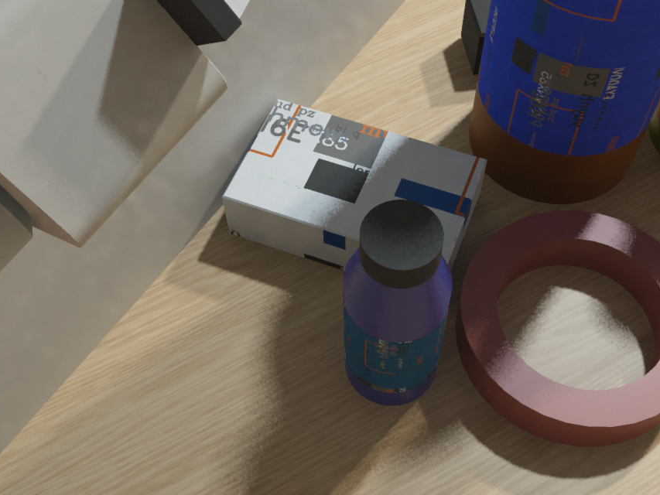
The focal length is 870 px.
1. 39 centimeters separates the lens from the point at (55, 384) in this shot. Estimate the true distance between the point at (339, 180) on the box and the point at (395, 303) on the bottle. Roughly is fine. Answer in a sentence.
The vector from the point at (339, 180) on the box to the point at (395, 303) on the bottle has a length of 11 centimeters.
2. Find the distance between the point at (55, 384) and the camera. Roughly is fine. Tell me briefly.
The camera depth at the point at (55, 384) is 39 centimeters.
